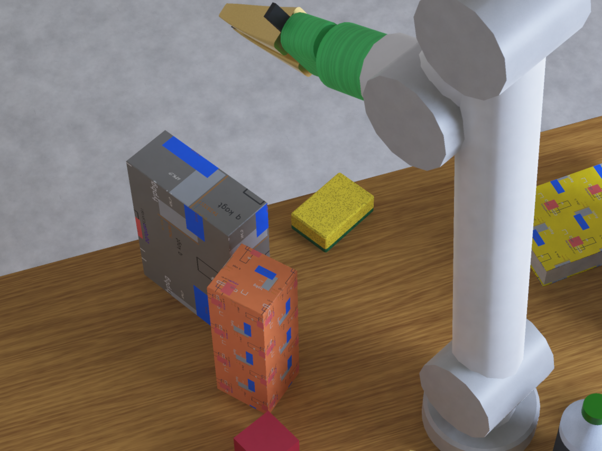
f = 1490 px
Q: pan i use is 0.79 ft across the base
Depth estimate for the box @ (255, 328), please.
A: About 5 ft.
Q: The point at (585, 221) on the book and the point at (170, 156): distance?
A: About 1.7 ft.
